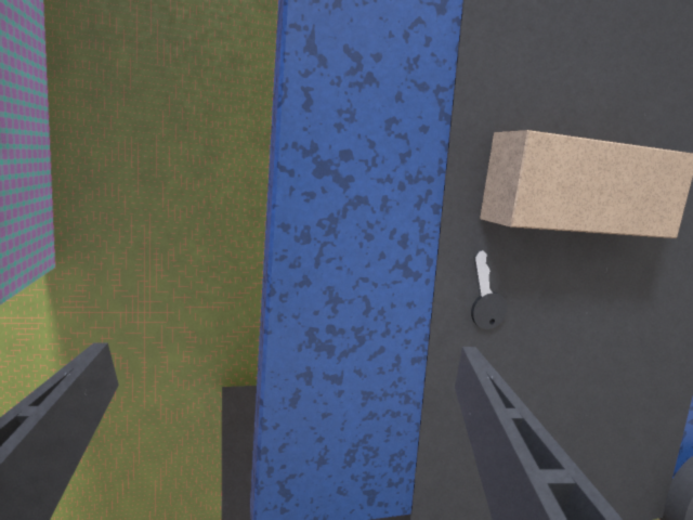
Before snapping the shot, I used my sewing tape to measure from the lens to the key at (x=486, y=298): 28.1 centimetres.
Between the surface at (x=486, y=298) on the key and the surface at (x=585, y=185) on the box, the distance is 8.6 centimetres.
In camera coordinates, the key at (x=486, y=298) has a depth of 28.1 centimetres.
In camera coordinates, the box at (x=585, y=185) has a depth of 24.7 centimetres.
